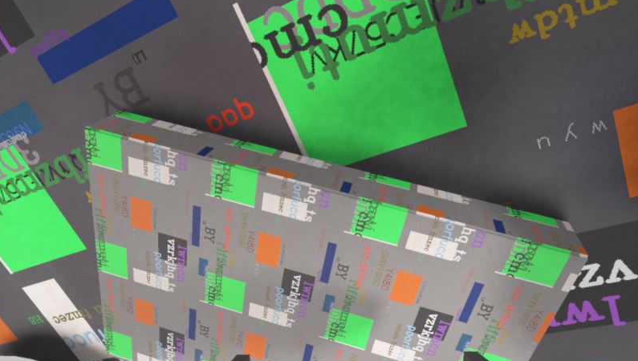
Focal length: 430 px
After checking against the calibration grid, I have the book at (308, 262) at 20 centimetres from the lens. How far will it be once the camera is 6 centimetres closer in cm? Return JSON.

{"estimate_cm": 14}

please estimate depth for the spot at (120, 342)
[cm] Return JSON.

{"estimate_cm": 26}

